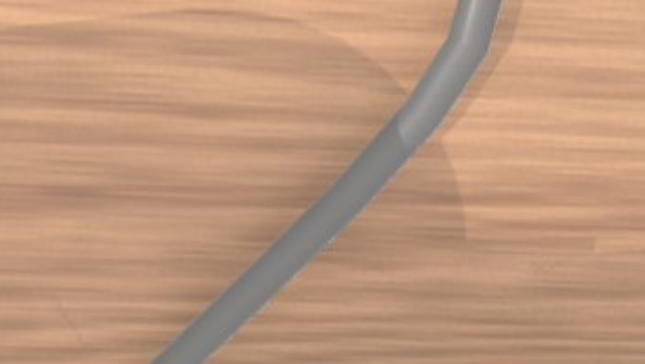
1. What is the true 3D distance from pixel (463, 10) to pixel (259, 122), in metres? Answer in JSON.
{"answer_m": 0.031}
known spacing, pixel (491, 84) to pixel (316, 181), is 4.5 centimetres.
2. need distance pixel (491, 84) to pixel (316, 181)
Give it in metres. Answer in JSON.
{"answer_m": 0.045}
